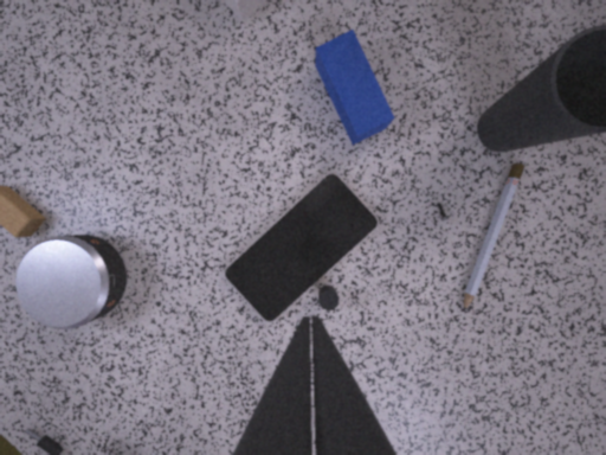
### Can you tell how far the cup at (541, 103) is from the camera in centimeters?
19.2 cm

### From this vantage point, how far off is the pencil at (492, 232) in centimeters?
27.1 cm

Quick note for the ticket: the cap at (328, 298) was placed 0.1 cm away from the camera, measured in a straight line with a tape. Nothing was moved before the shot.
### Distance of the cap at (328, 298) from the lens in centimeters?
I think there's been a mix-up: it looks like 26.3 cm, not 0.1 cm.

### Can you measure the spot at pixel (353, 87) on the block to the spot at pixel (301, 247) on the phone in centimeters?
15 cm

